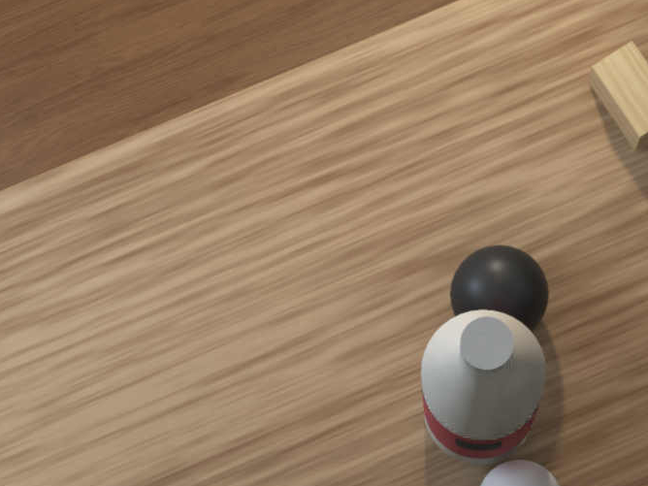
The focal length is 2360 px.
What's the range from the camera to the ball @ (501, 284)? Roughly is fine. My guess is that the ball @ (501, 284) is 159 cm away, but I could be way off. About 156 cm.
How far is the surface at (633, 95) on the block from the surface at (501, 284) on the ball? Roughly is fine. About 17 cm.
